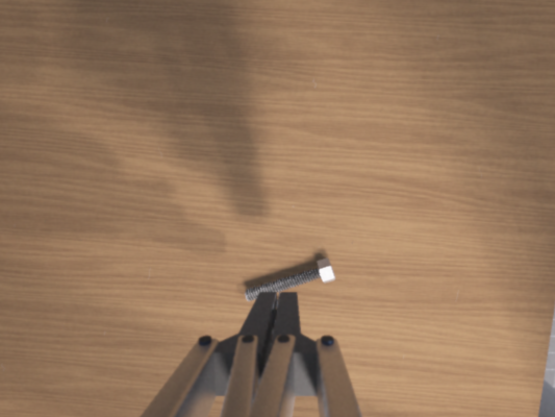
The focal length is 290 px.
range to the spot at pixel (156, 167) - 0.229 meters
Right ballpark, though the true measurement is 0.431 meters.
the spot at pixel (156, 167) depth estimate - 0.431 meters
